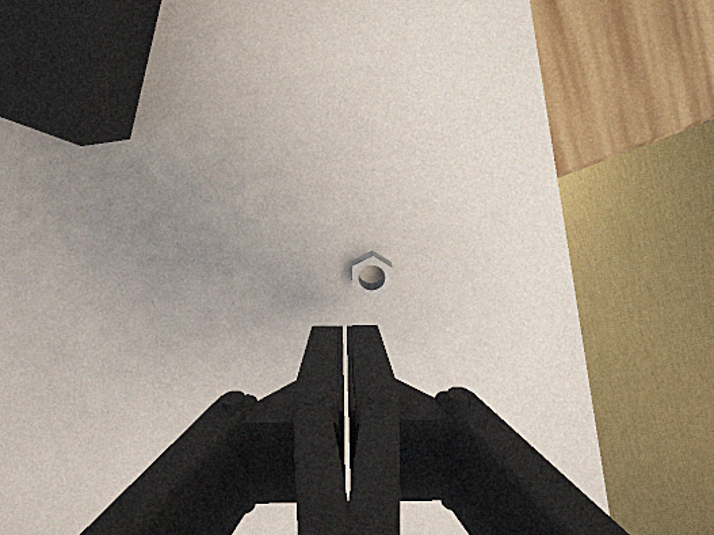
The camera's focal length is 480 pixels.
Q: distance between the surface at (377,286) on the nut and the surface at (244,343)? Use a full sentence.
The straight-line distance between the surface at (377,286) on the nut and the surface at (244,343) is 5.3 centimetres.

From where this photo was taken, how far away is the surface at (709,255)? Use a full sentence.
The z-distance from the camera to the surface at (709,255) is 105 centimetres.

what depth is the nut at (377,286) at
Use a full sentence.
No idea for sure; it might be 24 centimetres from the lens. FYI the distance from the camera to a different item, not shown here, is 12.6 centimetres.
Along the camera's viewing axis, the nut at (377,286) is 16 centimetres out.

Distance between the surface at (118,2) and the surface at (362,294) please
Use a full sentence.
Measured in 3D, the distance from the surface at (118,2) to the surface at (362,294) is 10.9 centimetres.

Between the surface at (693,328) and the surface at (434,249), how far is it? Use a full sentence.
The Euclidean distance from the surface at (434,249) to the surface at (693,328) measures 120 centimetres.

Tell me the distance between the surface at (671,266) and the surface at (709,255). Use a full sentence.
Between the surface at (671,266) and the surface at (709,255), the distance is 7.8 centimetres.

